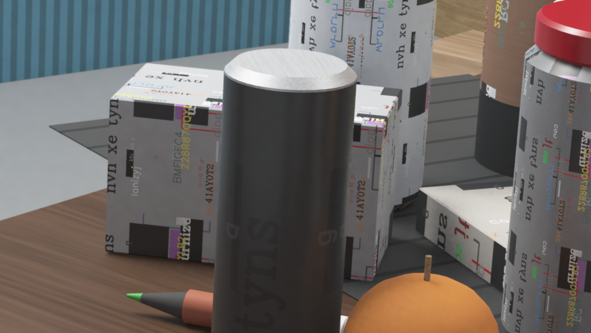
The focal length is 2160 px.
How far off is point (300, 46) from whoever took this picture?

Roughly 1088 mm.

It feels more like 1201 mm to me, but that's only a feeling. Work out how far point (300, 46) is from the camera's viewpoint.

Roughly 1088 mm.

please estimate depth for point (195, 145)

Roughly 1004 mm.

